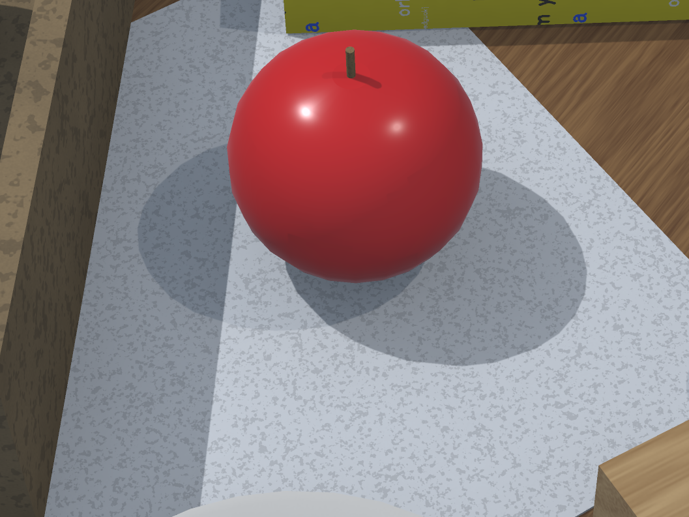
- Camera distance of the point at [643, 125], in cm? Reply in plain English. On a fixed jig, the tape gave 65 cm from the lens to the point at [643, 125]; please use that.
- The depth is 65 cm.
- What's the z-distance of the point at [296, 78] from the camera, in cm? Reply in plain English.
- The depth is 57.6 cm.
